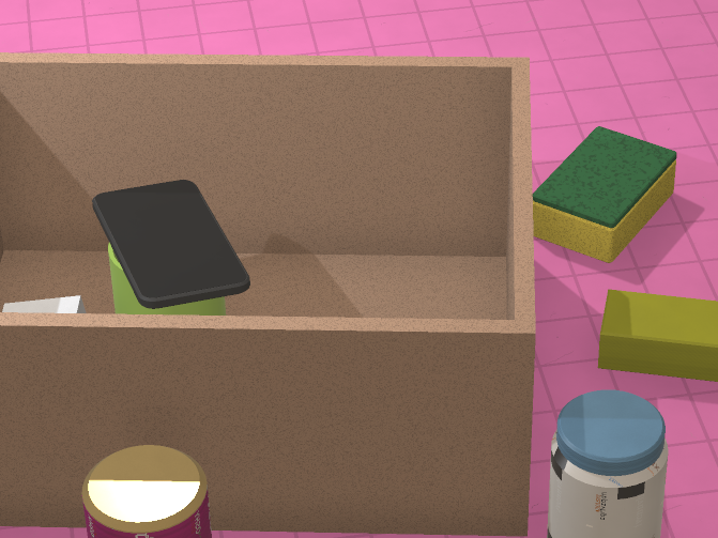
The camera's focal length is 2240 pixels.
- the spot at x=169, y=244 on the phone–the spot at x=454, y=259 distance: 0.25 m
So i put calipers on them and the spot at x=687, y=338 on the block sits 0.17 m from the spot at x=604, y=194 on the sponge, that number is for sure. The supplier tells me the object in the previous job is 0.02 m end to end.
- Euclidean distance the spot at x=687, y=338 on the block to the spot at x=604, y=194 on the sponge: 0.17 m
